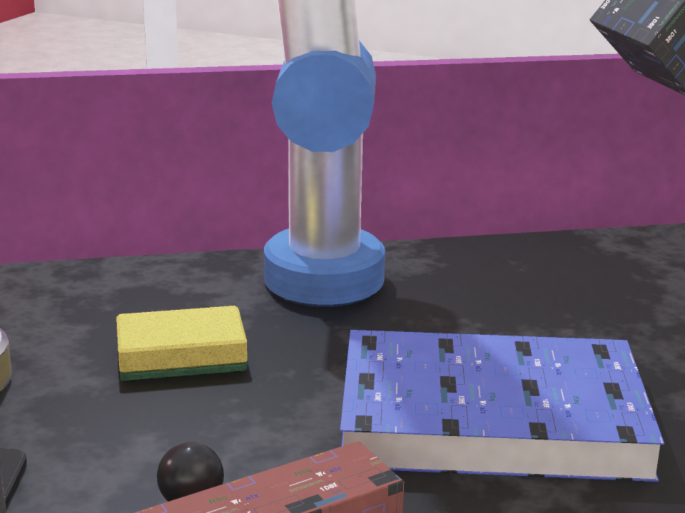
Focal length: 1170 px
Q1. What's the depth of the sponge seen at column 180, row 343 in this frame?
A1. 84.1 cm

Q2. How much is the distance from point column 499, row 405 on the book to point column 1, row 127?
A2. 62.5 cm

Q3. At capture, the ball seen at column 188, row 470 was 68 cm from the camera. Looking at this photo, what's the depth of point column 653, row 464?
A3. 73.2 cm

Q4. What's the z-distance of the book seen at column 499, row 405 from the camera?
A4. 76.1 cm

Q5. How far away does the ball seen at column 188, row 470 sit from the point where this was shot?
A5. 68 cm

